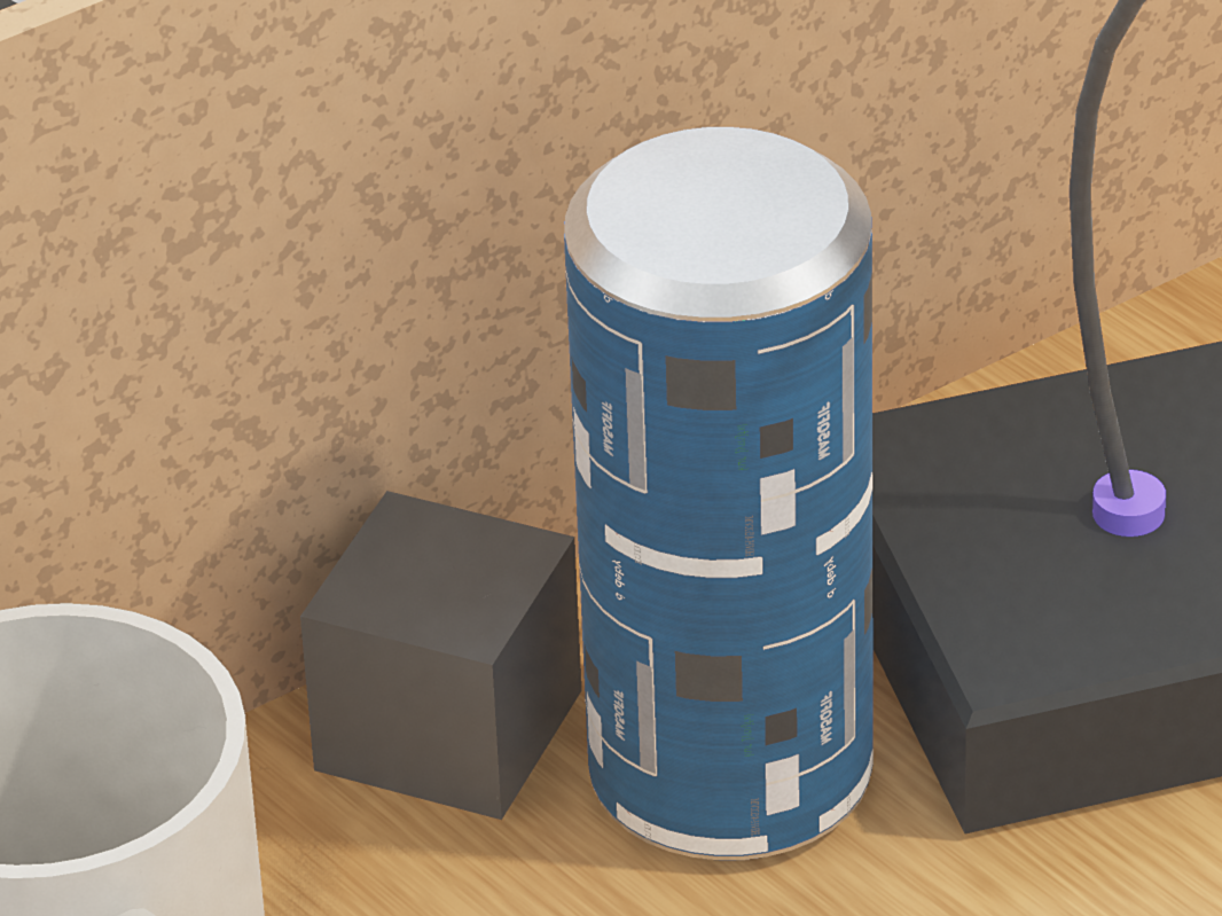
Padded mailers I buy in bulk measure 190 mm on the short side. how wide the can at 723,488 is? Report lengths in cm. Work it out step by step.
Distance ≈ 97.4 cm
Edges: (576, 494), (871, 494)
Apparent span = 871 - 576 = 295 px
Focal length ≈ 5510 px
Actual span = distance · apparent span / focal length = 97.4 · 295 / 5510 = 5.2 cm
